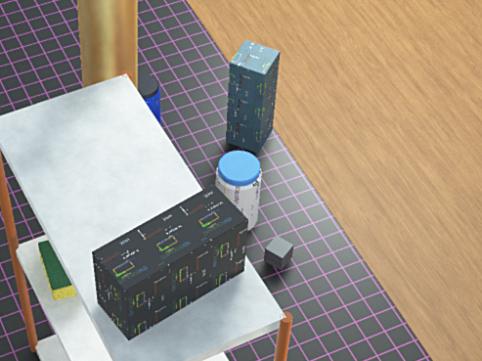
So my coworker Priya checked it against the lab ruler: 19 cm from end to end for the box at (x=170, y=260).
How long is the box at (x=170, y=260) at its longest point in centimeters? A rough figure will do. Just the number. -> 19
